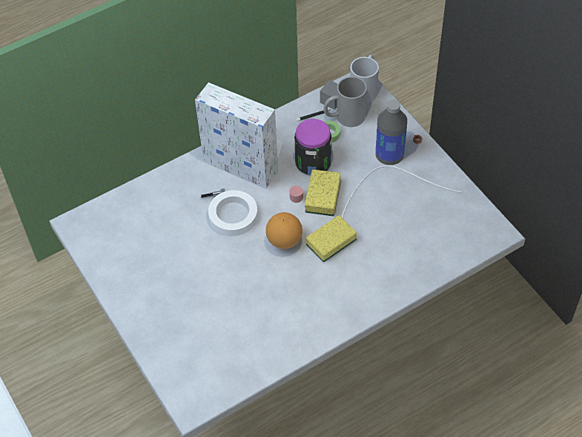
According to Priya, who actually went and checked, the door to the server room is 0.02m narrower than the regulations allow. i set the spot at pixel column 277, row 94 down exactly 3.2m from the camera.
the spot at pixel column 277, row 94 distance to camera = 3.2m
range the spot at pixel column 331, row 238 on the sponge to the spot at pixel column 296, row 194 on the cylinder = 0.15m
